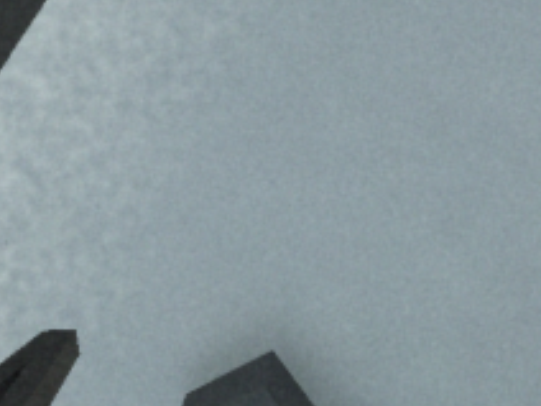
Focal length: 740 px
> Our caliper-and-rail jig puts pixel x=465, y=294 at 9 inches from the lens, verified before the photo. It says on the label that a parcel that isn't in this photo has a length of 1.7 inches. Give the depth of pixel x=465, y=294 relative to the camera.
9 inches
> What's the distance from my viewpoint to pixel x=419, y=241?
~8.8 inches
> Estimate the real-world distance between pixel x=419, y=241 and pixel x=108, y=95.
~4 inches
